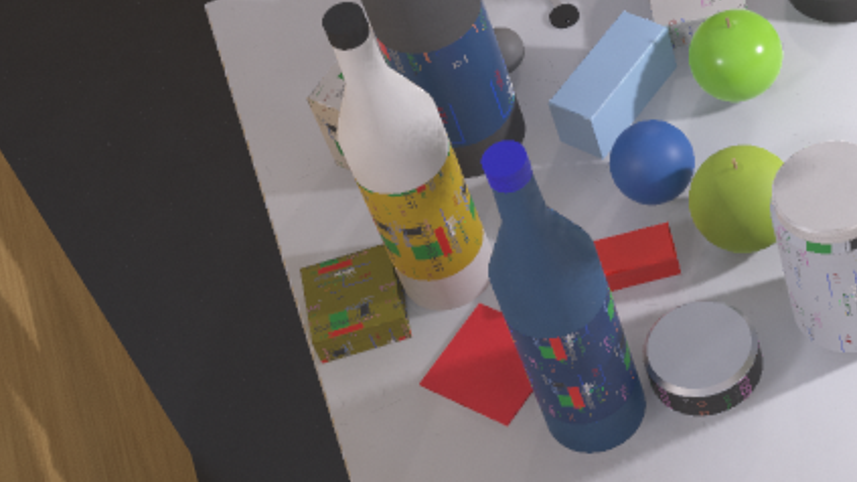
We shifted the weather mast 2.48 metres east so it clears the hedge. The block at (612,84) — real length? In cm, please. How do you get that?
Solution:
Distance ≈ 187.7 cm
Edges: (566, 142), (660, 25)
Size in the image = √((660 − 566)² + (142 − 25)²) = 150 px
Focal length ≈ 2340 px
Actual size = distance × size in the image / focal length = 187.7 × 150 / 2340 = 12.0 cm
